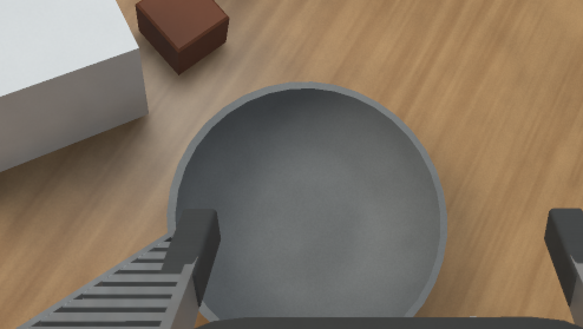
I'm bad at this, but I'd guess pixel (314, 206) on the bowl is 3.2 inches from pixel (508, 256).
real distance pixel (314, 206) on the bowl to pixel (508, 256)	3.8 inches
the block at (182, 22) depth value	10.5 inches
